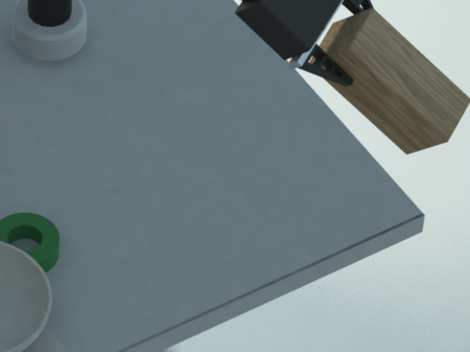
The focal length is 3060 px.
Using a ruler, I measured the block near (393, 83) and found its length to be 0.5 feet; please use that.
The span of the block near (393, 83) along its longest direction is 0.5 feet.
